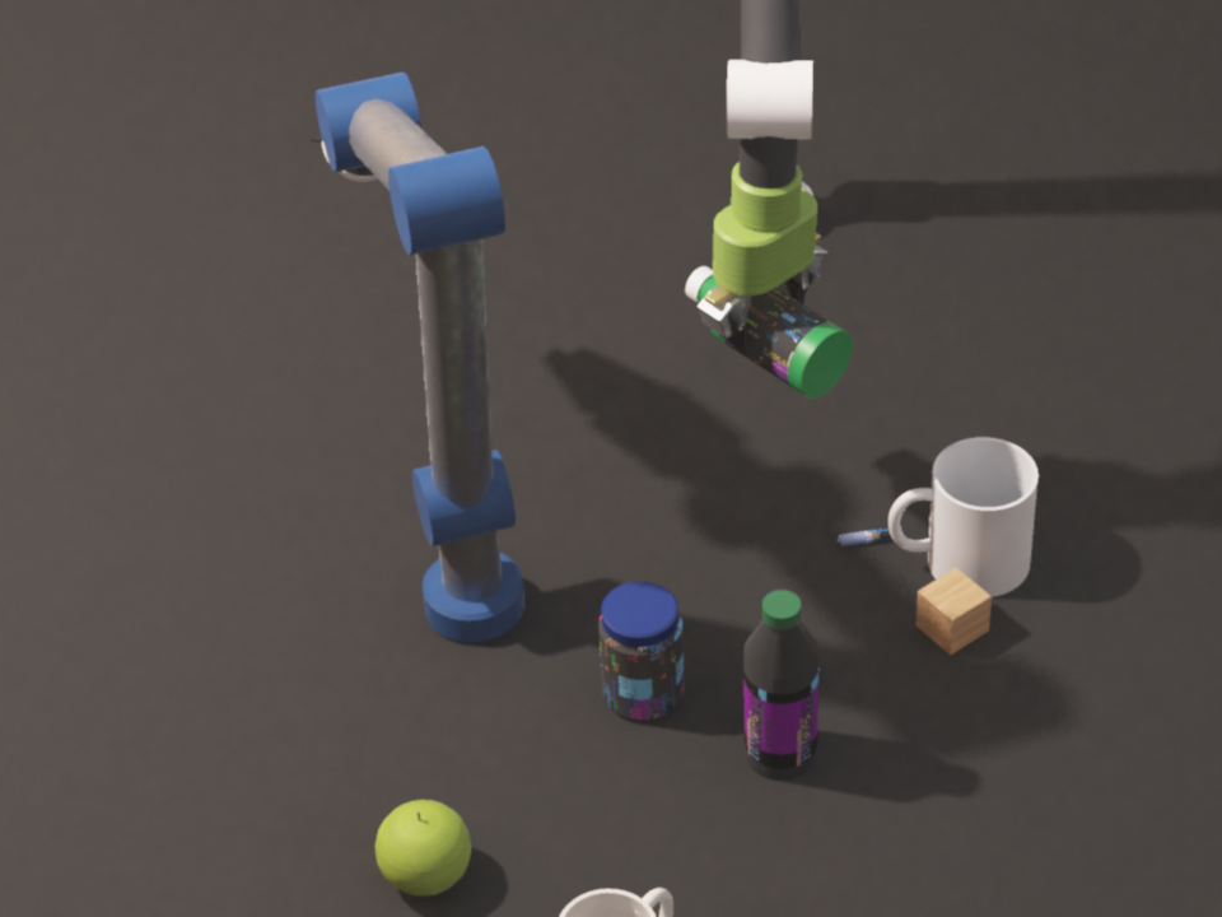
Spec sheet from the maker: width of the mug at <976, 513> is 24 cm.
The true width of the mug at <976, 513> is 24 cm.
